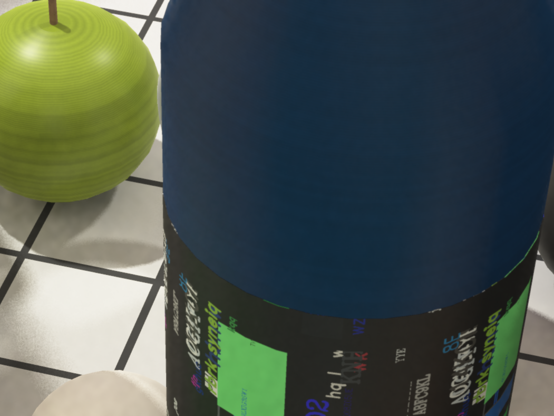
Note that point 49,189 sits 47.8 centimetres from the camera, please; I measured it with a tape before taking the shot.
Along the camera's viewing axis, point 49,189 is 47.8 centimetres out.
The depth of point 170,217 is 29.6 centimetres.
